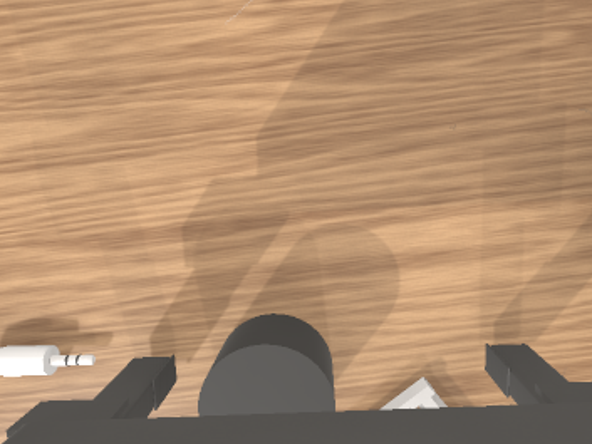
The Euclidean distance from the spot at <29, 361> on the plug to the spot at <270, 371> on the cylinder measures 8 centimetres.
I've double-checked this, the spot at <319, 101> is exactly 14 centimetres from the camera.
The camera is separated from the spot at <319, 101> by 14 centimetres.
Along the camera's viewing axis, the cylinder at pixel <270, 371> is 12 centimetres out.
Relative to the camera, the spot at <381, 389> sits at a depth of 15 centimetres.
